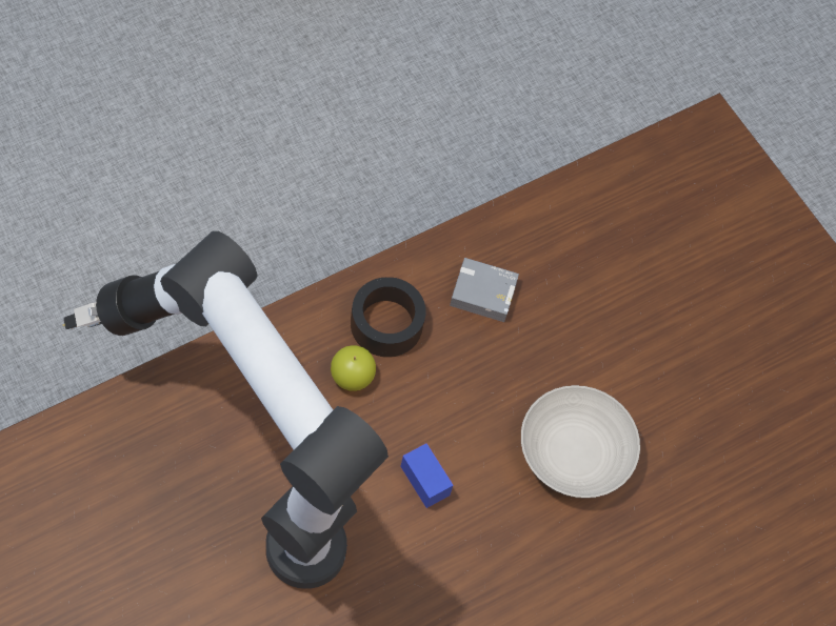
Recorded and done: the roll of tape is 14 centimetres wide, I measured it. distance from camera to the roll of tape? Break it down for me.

Physical size ≈ 14.0 cm (given)
Endpoints: (352, 310), (423, 324)
Size in the image = √((423 − 352)² + (324 − 310)²) = 72 px
Focal length ≈ 1580 px
Depth = focal length × physical size ÷ size in the image = 1580 × 14.0 ÷ 72 = 307.2 cm
